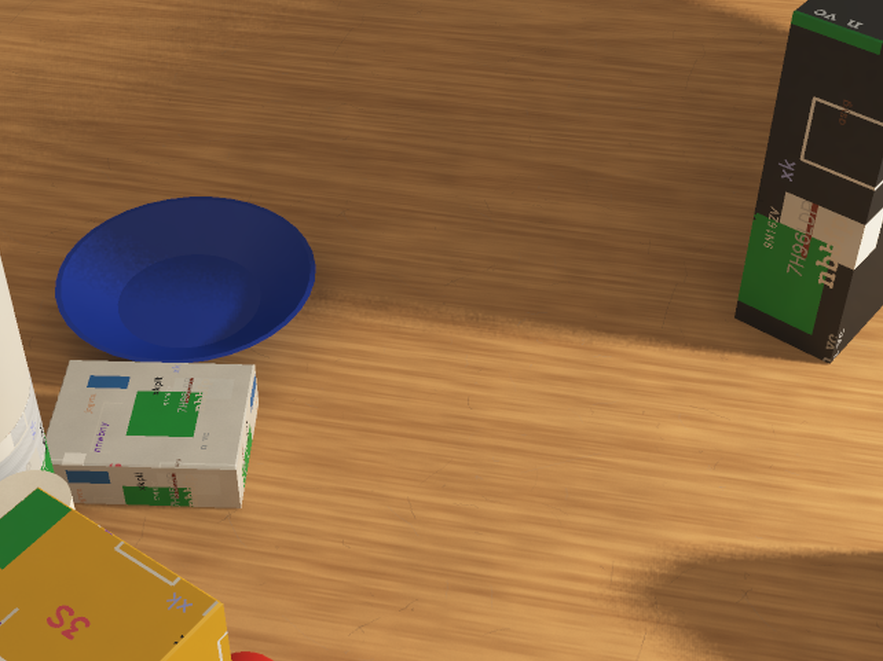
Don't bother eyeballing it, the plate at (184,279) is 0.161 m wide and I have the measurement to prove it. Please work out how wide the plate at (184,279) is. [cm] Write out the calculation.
Real size = 16.1 cm, as given
There's nothing to calculate: the width is 16.1 cm.
